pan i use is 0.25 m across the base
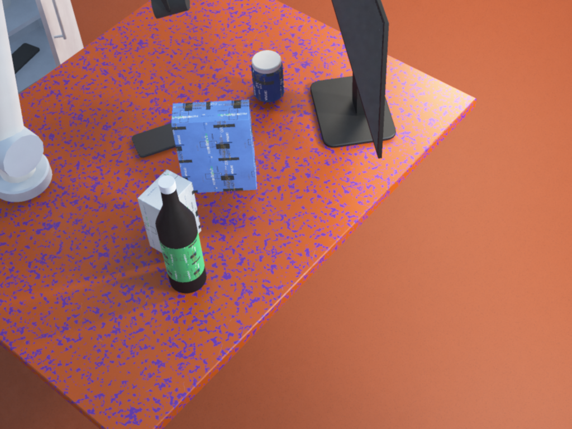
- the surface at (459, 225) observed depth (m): 2.73
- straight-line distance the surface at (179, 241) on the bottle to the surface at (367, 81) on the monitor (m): 0.51
